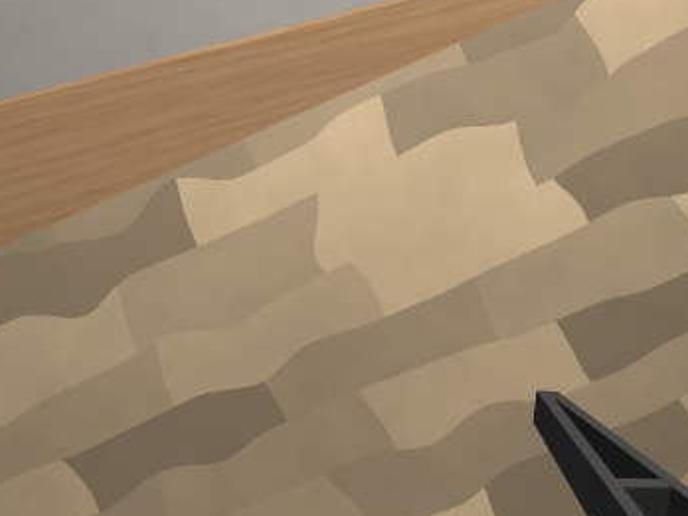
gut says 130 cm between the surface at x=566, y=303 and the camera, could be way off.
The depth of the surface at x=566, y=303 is 29.7 cm.
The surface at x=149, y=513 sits 29.6 cm from the camera.
